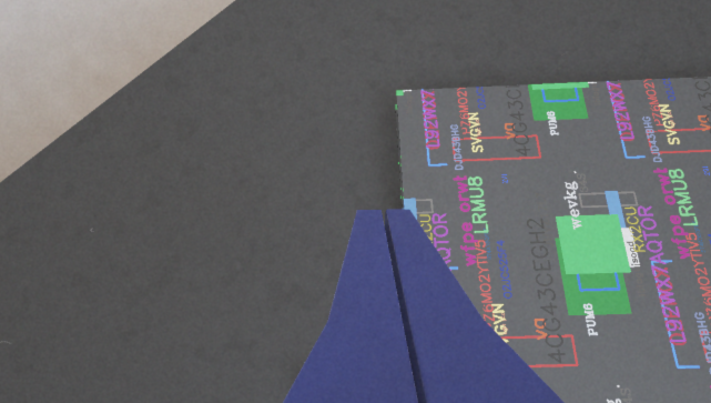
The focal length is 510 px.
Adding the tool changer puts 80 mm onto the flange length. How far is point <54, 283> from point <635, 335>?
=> Around 215 mm
